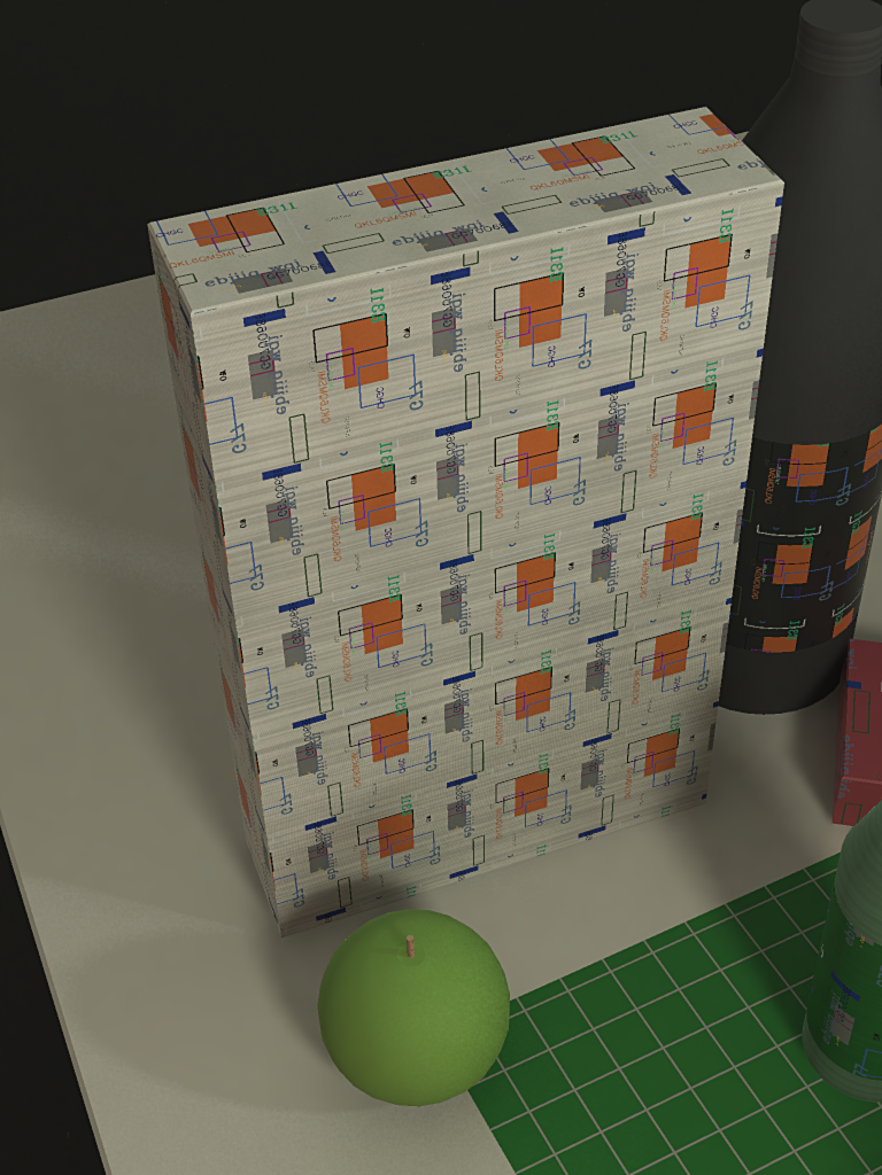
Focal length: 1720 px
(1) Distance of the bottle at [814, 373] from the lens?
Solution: 64.9 centimeters
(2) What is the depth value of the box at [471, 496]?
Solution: 57.5 centimeters
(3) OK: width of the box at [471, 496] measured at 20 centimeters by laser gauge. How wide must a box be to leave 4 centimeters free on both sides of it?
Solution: 28 centimeters
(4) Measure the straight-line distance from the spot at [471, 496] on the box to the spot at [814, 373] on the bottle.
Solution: 16.2 centimeters
